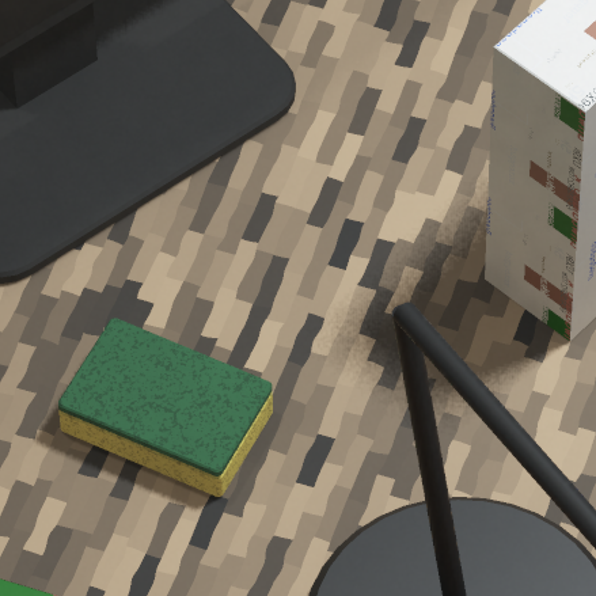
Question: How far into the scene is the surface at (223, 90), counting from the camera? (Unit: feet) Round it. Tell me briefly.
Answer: Roughly 8 ft.

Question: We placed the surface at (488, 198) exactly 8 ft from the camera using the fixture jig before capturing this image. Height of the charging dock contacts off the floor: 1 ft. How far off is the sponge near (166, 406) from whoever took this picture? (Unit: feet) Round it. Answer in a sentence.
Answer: It's 8 ft away.

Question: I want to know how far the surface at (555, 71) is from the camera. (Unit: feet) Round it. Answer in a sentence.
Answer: The depth is 8 ft.

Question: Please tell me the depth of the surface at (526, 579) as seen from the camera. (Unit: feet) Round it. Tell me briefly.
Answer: 8 ft.

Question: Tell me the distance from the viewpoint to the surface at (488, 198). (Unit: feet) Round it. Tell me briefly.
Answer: Depth: 8 ft.

